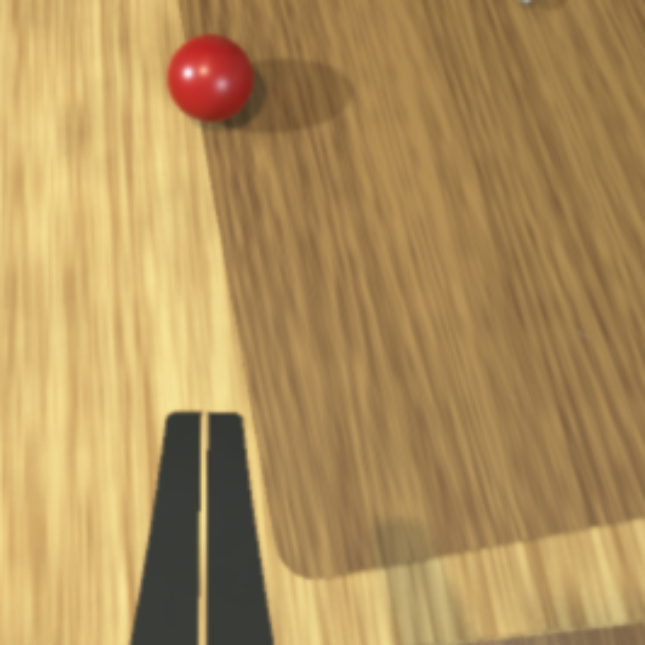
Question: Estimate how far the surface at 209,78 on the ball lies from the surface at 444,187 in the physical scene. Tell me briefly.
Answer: I get 4.7 in.

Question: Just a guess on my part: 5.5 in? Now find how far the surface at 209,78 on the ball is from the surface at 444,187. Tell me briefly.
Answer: It comes to 4.7 in.

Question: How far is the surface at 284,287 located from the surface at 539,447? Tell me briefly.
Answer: Somewhere around 4.7 in.

